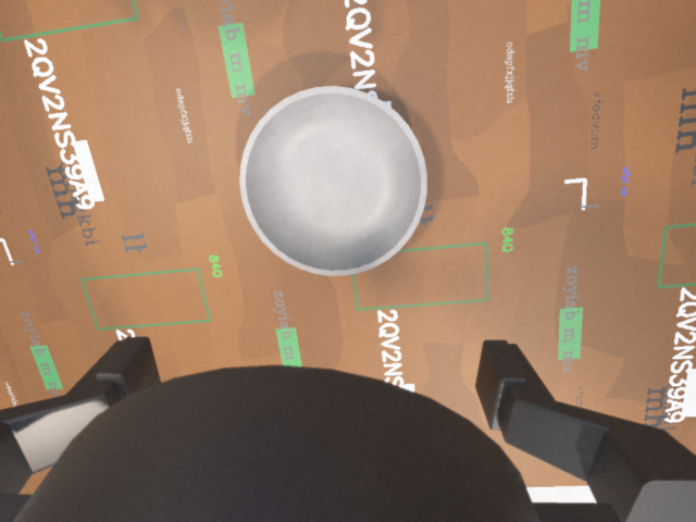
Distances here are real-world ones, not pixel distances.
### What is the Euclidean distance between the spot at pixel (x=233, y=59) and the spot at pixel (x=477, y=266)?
0.171 m

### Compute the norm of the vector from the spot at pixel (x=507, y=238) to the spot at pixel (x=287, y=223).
0.121 m

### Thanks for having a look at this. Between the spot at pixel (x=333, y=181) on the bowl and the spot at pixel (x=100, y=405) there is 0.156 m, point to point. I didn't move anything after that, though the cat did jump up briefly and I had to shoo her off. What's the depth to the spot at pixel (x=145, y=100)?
0.224 m

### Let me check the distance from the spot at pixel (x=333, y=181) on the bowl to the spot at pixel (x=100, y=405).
0.156 m

